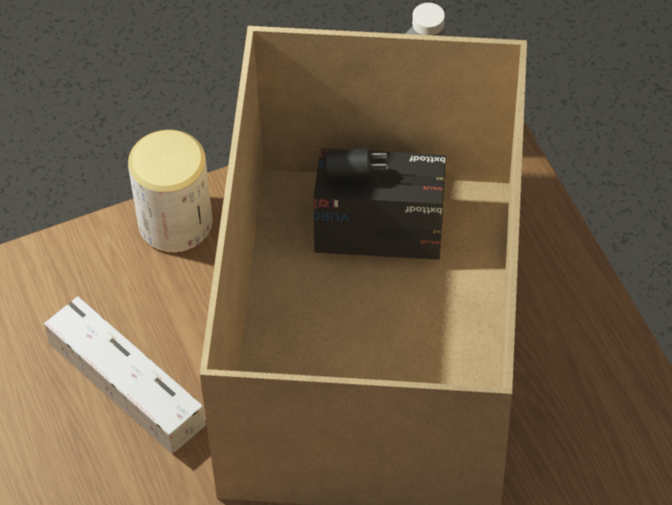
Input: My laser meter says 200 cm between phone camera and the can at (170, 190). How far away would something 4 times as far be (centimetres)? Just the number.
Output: 800
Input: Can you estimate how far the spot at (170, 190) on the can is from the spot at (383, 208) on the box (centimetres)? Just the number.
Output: 20
